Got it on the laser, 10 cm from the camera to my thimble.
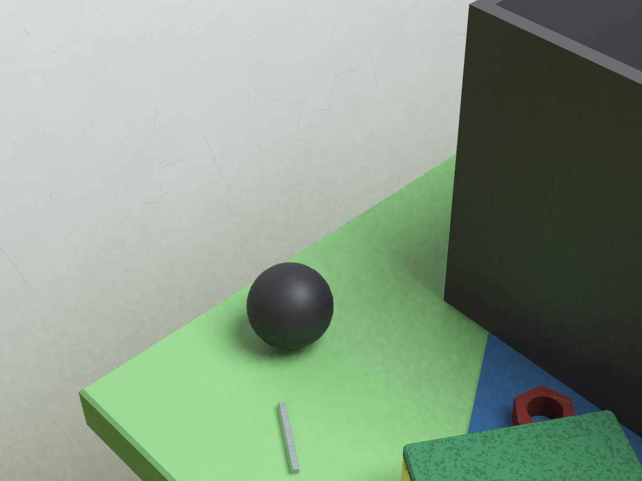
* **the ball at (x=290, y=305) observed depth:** 49 cm
